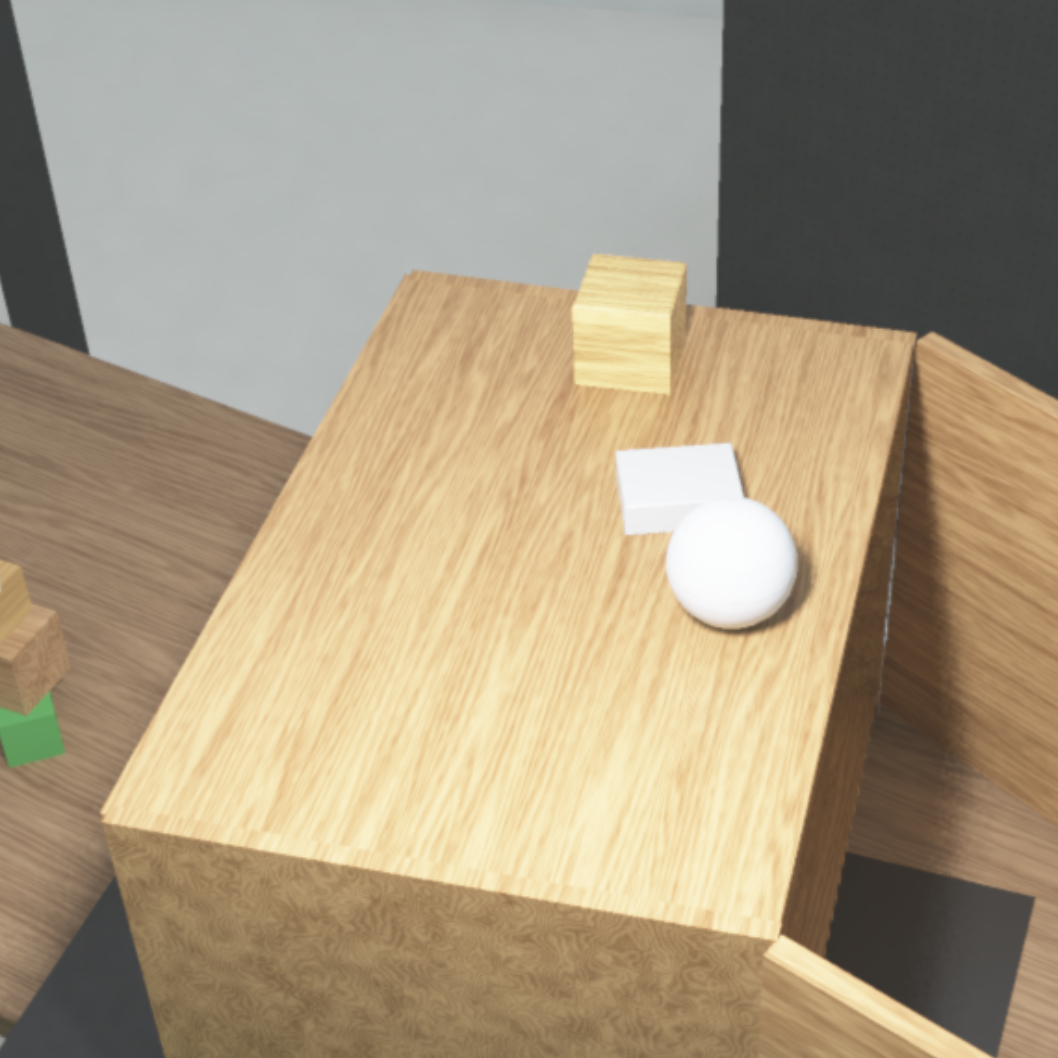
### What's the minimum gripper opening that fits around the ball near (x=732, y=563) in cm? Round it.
6 centimeters.

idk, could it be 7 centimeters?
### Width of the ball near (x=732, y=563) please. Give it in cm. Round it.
6 centimeters.

